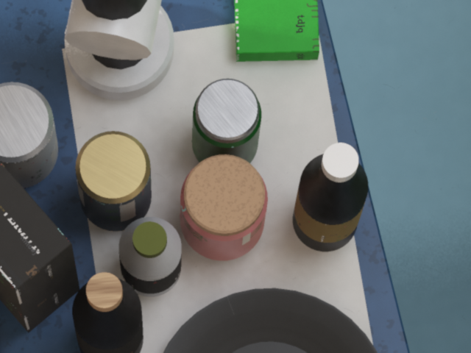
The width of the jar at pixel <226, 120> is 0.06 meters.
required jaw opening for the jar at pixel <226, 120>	0.06 meters
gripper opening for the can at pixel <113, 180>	0.06 meters
